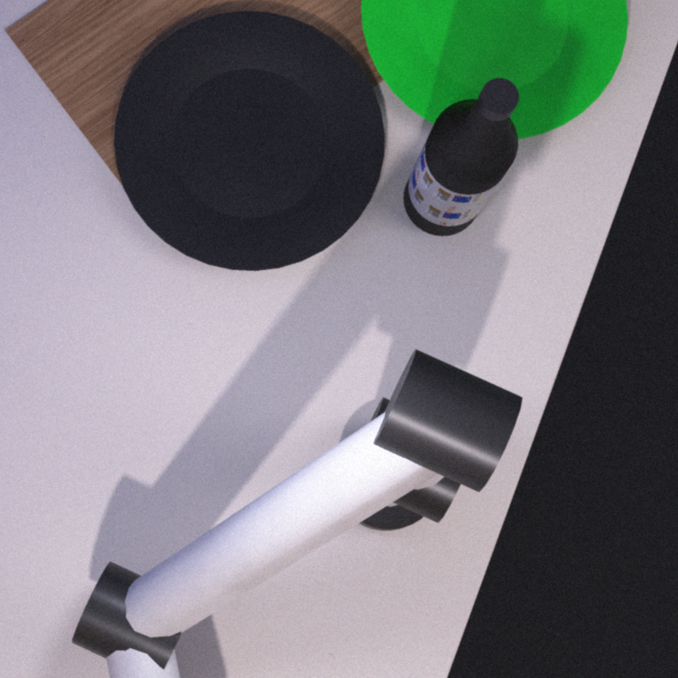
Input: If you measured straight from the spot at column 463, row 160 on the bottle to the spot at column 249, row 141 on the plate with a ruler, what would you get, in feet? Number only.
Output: 0.9
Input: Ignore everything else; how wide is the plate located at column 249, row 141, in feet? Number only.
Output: 0.9
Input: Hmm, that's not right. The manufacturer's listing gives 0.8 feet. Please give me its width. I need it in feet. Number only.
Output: 0.8
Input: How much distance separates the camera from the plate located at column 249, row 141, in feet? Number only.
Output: 4.4
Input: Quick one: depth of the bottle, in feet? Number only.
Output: 3.8
